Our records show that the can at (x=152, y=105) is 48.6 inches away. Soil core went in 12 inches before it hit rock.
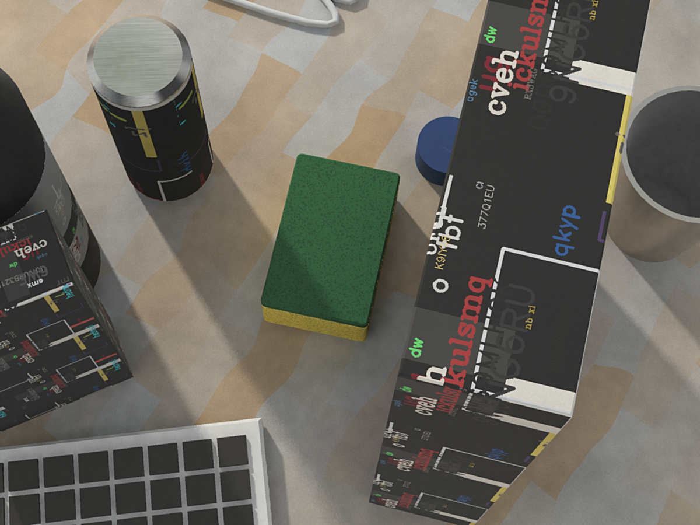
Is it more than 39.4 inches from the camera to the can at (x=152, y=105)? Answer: Yes.
